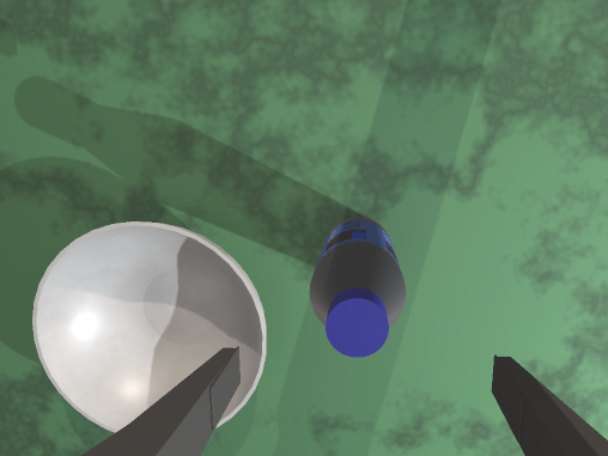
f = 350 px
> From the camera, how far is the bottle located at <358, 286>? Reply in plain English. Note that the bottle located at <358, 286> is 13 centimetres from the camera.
The depth of the bottle located at <358, 286> is 13 centimetres.
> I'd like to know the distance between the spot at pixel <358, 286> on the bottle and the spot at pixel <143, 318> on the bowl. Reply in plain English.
The direct distance between the spot at pixel <358, 286> on the bottle and the spot at pixel <143, 318> on the bowl works out to 16.9 centimetres.
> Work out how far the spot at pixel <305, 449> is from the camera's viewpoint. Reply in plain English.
The distance from the camera to the spot at pixel <305, 449> is 25 centimetres.
